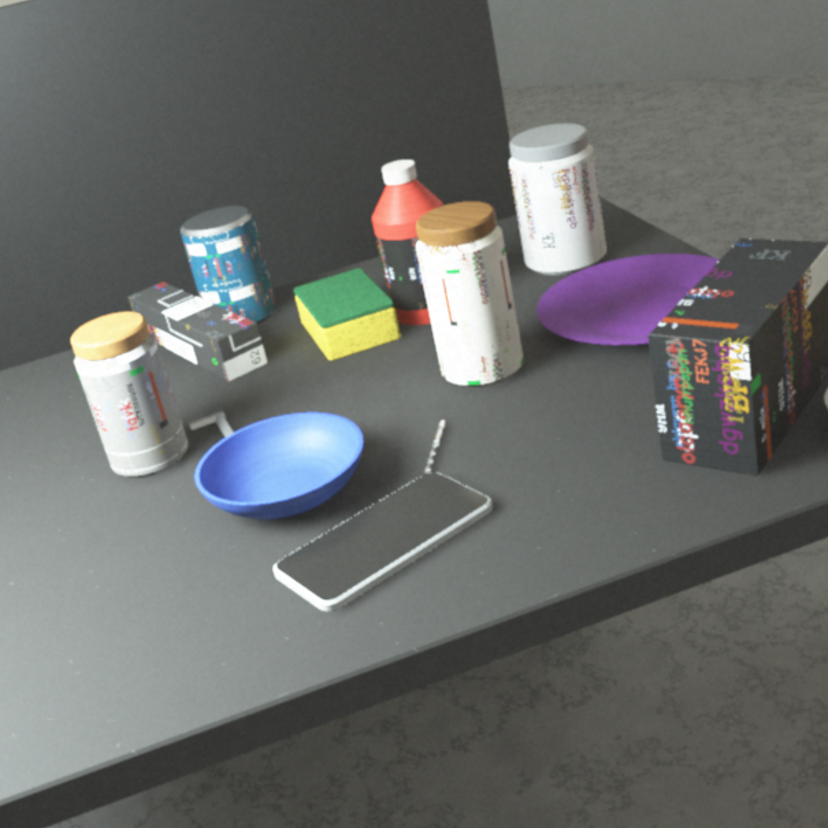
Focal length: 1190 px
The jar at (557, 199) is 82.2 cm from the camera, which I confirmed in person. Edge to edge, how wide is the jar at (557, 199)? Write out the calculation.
Distance from the camera ≈ 82.2 cm (from the question)
Endpoints: (516, 204), (599, 194)
Size in the image = √((599 − 516)² + (204 − 194)²) = 84 px
Actual size = distance from the camera × size in the image / focal length = 82.2 × 84 / 1190 = 5.8 cm
